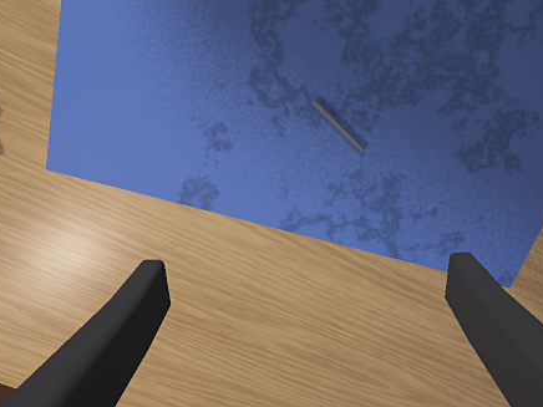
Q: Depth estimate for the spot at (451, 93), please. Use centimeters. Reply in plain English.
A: That's 38.8 centimetres.
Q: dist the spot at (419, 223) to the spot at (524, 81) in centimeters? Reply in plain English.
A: Roughly 17.7 centimetres in a straight line.
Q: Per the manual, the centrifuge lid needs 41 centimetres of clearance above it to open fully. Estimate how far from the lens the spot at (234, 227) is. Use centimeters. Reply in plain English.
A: It's about 45.5 centimetres away.
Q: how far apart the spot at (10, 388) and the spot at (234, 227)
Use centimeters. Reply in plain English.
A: I'd say 132.8 centimetres.
